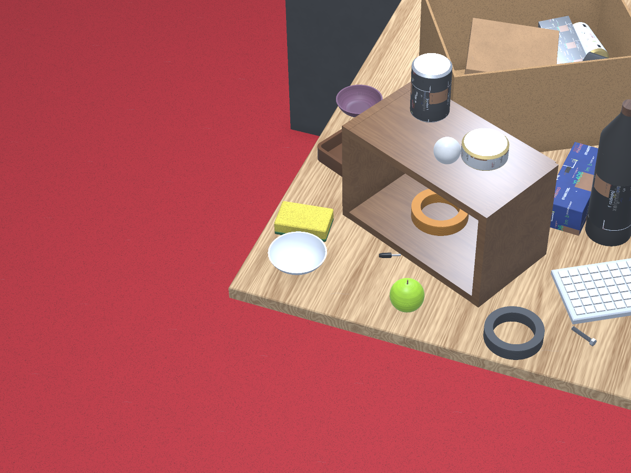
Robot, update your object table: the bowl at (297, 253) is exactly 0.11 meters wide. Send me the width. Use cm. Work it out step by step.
True span ≈ 11.0 cm, as given
No estimate is needed, so the answer is 11.0 cm.
